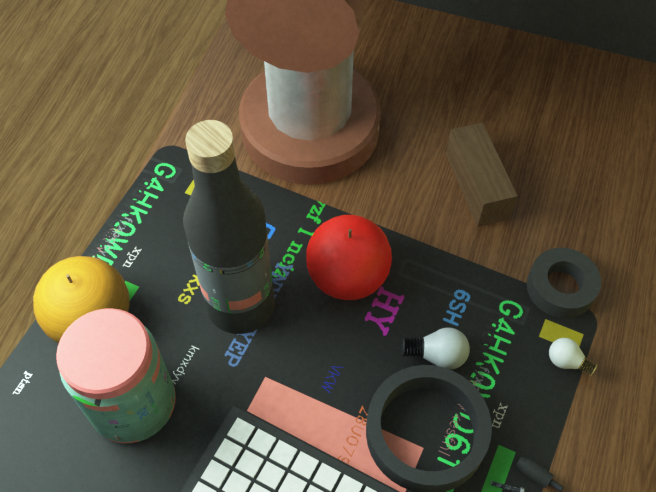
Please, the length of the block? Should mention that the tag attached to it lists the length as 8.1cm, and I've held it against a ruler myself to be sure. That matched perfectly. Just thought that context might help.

8.1cm

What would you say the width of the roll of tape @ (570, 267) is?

5cm

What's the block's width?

3.9cm

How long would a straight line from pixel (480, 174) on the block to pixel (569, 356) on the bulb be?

15.4cm

